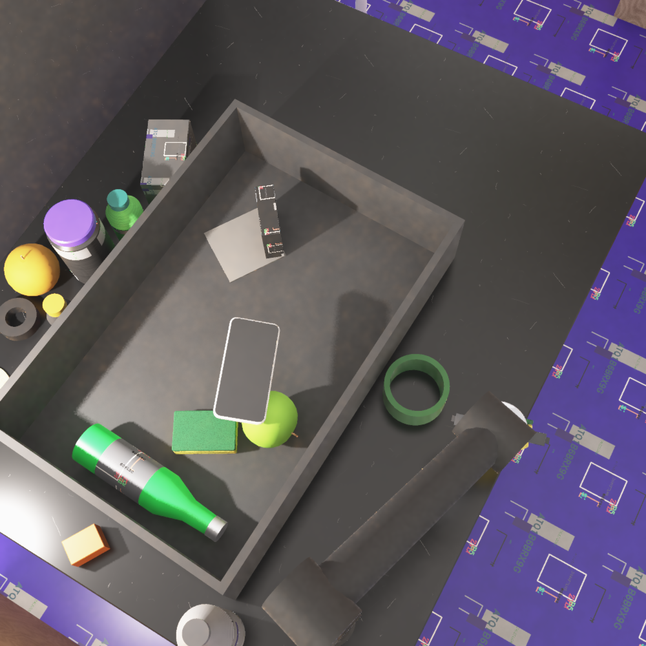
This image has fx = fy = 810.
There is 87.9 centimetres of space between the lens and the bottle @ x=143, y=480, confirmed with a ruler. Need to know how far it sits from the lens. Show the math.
Distance from the camera = 87.9 cm (from the question)
No estimate is needed, so the answer is 87.9 cm.
